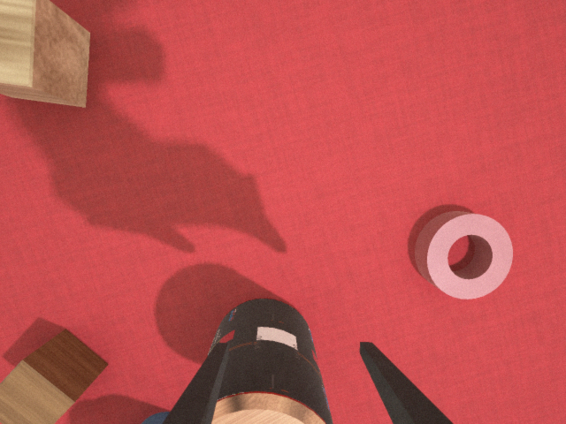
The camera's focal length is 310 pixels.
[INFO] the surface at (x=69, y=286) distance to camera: 8.9 inches
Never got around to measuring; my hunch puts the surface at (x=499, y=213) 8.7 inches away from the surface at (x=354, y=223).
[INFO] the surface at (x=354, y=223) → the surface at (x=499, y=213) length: 4.3 inches
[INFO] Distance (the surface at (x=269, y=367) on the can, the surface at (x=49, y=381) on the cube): 6 inches
